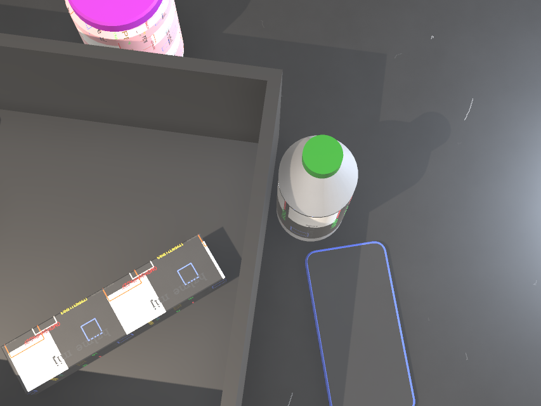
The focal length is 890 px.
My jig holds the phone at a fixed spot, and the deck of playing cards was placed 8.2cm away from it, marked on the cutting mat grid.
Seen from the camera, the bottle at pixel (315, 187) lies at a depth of 67.8cm.
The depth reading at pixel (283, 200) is 72.7cm.
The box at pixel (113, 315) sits 76.3cm from the camera.
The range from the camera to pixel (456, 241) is 82.2cm.
